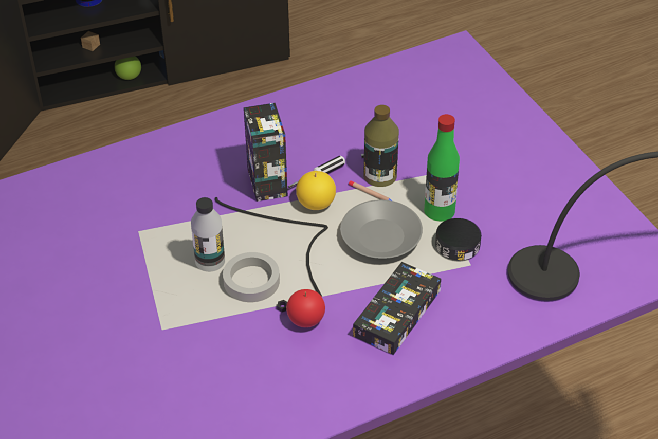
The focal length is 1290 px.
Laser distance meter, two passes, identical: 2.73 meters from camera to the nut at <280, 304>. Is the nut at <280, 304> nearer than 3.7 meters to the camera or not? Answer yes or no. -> Yes
